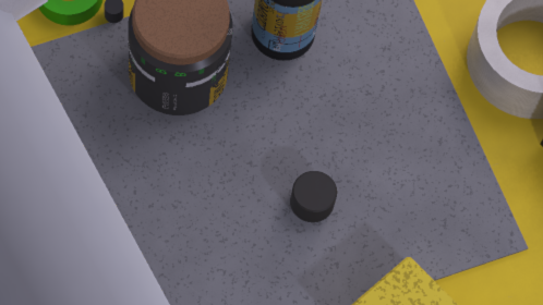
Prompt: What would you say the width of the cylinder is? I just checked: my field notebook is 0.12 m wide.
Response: around 0.04 m

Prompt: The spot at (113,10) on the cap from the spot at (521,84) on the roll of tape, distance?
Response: around 0.34 m

